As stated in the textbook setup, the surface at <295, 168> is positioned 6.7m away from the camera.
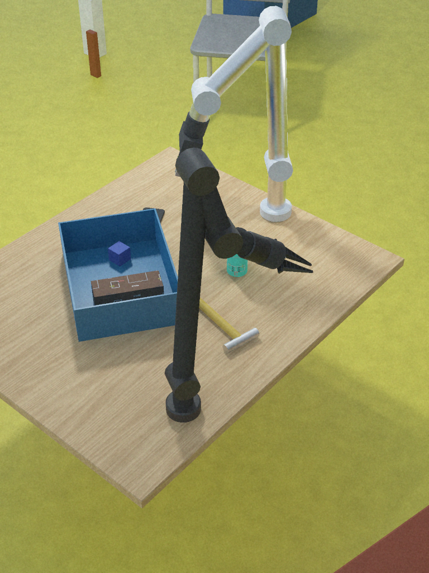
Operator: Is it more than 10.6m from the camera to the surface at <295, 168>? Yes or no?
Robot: No
